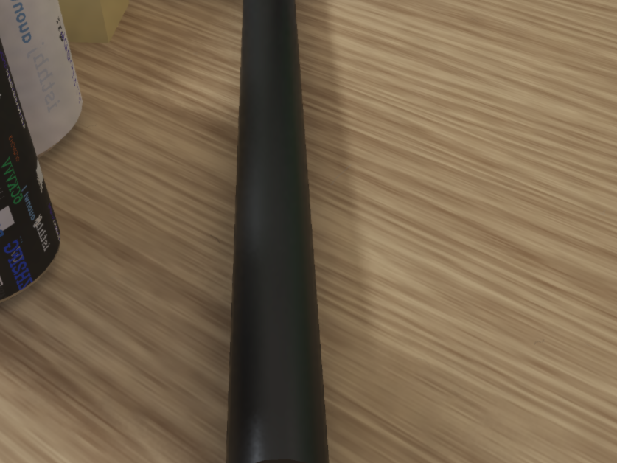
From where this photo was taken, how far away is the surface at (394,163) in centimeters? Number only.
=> 29.4
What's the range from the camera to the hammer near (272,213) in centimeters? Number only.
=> 23.5
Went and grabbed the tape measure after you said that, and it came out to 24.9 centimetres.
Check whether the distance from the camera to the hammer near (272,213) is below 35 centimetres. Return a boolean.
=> true
